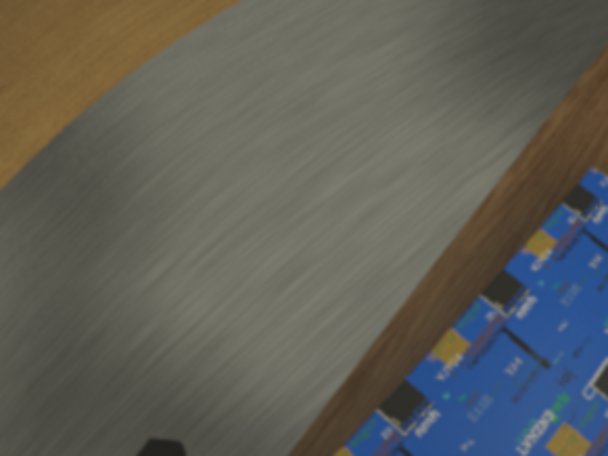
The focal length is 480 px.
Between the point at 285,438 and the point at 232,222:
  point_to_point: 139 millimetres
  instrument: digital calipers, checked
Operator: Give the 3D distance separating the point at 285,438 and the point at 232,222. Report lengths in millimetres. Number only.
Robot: 139
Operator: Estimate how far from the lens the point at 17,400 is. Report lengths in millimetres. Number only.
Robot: 281
